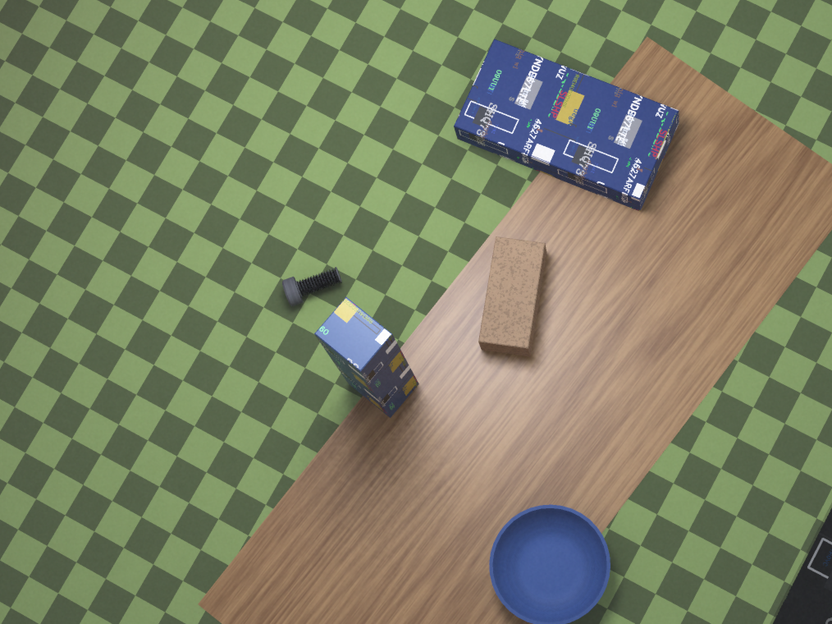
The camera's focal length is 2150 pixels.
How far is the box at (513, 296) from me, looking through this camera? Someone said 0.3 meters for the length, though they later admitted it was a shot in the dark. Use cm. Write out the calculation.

Physical size ≈ 10.1 cm
Opposite edges: (503, 352), (521, 239)
Apparent size = sqrt((521 - 503)^2 + (352 - 239)^2) = 114 px
Depth = focal length * physical size / apparent size = 2150 * 10.1 / 114 = 190.5 cm
